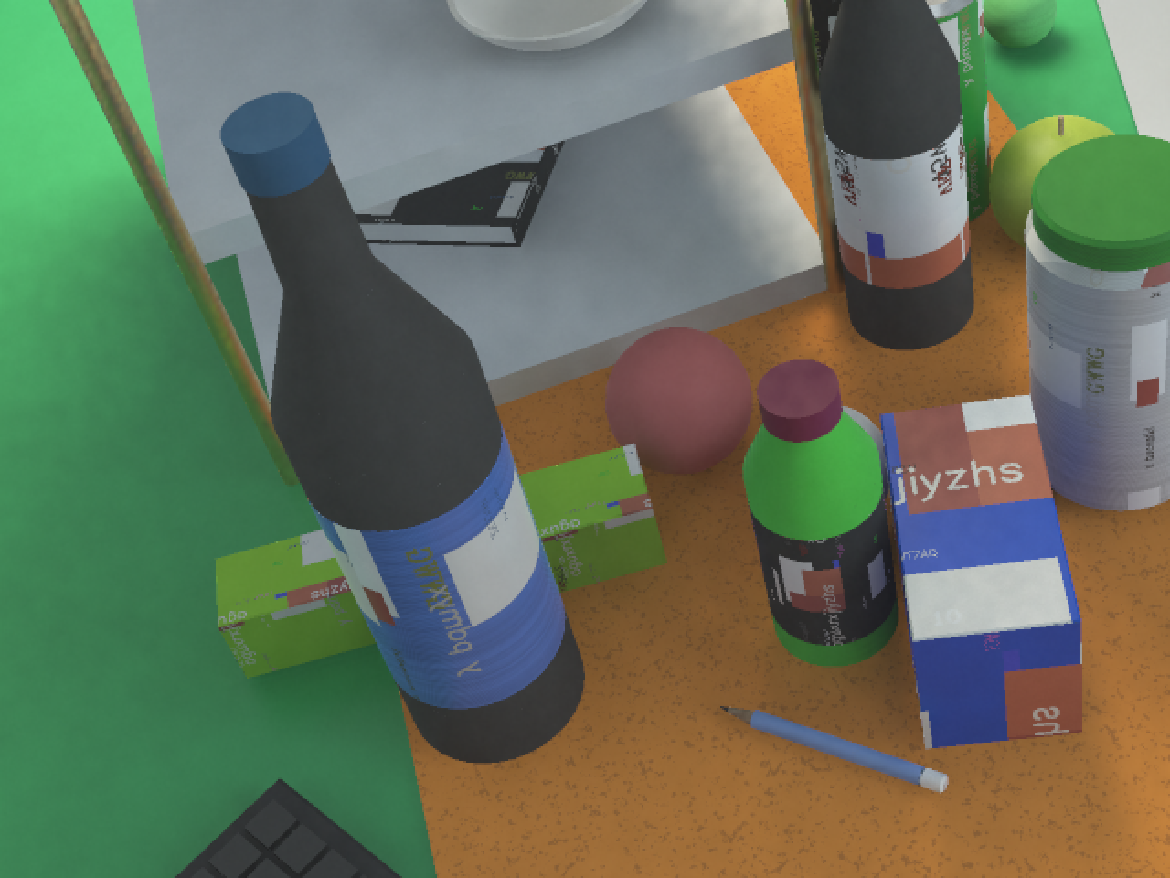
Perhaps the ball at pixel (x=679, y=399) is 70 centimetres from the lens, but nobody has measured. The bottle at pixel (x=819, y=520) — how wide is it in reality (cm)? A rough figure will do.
5
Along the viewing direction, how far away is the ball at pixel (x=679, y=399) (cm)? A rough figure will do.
78
